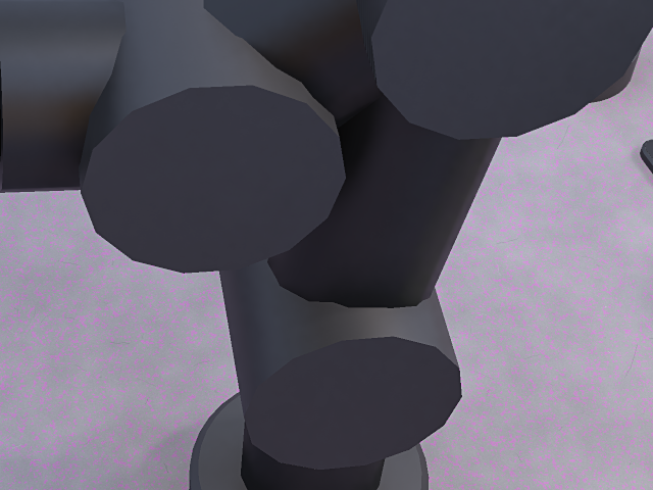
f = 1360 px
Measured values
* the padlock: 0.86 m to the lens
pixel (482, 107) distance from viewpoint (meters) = 0.427
